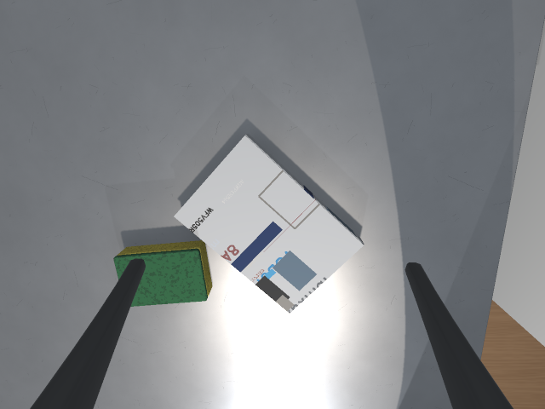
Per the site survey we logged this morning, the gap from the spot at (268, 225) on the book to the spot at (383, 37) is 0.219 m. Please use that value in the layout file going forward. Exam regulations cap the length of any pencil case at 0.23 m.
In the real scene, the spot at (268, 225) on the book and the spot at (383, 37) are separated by 0.219 m, point to point.
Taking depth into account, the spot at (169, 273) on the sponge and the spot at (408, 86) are 0.317 m apart.
